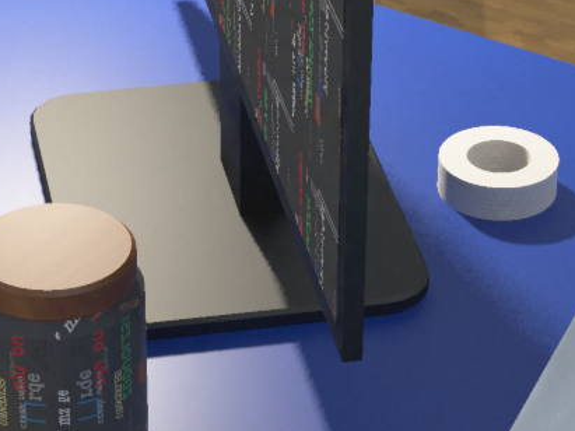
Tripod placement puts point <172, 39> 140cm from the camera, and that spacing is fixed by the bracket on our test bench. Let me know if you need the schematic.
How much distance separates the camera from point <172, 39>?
No need to estimate: it's 140cm.
